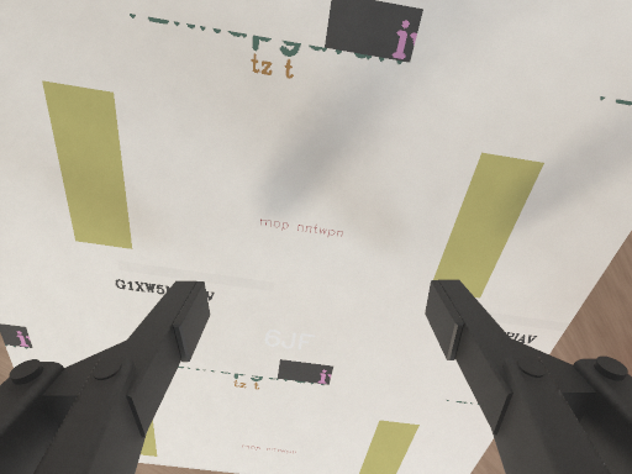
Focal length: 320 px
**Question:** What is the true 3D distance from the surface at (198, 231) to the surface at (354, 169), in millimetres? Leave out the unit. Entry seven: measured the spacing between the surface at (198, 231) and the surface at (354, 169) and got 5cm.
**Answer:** 50

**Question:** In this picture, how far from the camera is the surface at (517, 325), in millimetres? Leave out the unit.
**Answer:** 111

